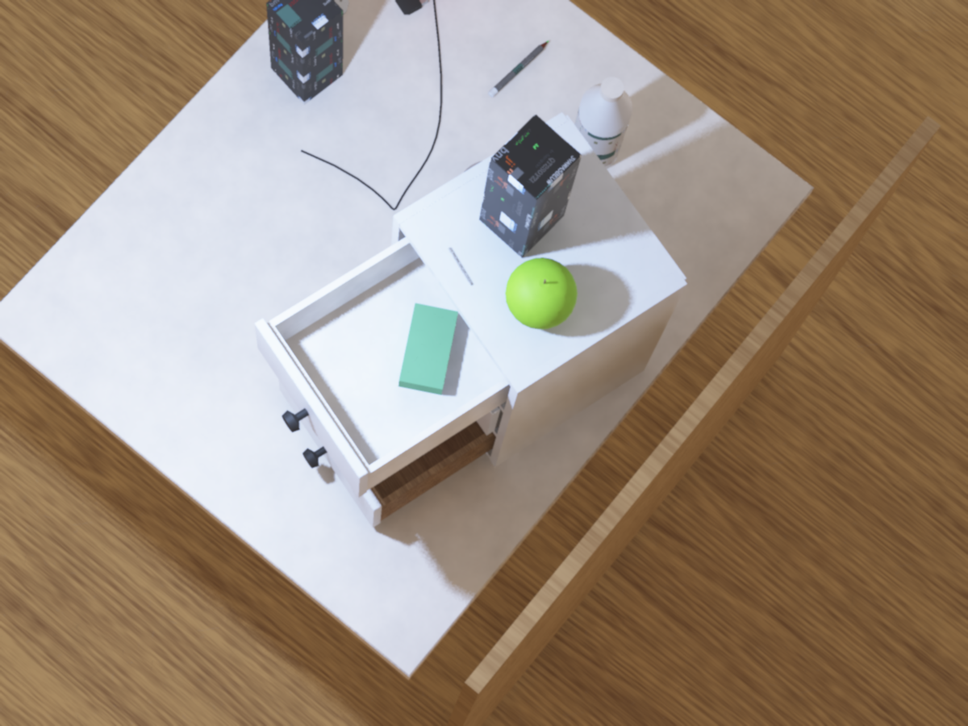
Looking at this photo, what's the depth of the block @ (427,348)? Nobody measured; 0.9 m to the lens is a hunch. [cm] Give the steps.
Actual size ≈ 10.5 cm
Endpoints: (419, 390), (436, 307)
Size in pixels = √((436 − 419)² + (390 − 307)²) = 85 px
Focal length ≈ 2150 px
Depth = focal length × actual size / size in pixels = 2150 × 10.5 / 85 = 265.6 cm
